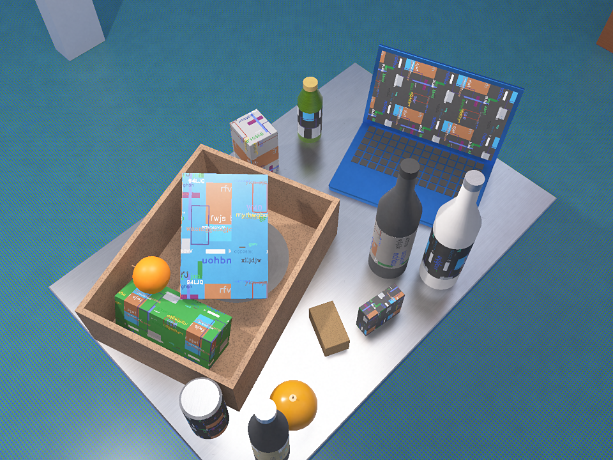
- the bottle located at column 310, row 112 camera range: 1307 mm
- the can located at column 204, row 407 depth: 950 mm
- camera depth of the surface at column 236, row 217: 1113 mm
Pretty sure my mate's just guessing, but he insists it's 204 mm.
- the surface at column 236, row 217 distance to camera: 1113 mm
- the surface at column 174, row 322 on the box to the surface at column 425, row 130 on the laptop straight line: 678 mm
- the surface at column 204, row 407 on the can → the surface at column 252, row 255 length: 279 mm
